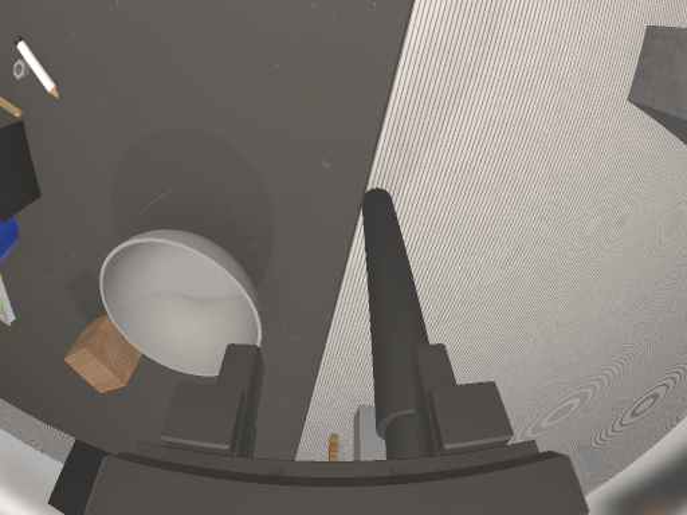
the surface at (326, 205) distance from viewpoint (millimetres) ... 257
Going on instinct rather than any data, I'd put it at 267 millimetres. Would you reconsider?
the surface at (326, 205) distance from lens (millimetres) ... 257
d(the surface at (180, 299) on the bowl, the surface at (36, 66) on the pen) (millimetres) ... 260
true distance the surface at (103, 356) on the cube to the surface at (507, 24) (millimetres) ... 1075
